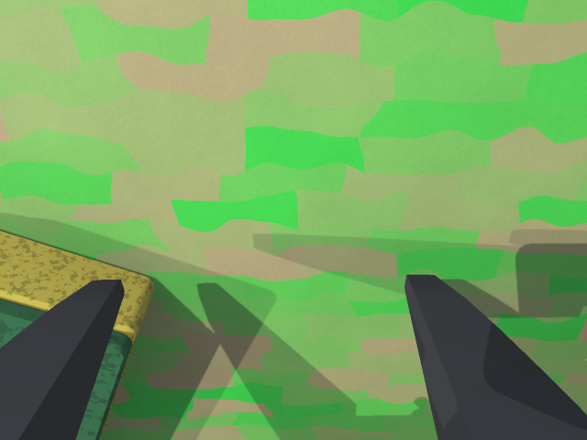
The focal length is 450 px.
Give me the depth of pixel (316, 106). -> 11.7 centimetres.
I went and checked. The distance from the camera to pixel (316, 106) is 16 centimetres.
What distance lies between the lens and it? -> 16 centimetres.
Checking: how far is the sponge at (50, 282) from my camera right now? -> 17.9 centimetres.
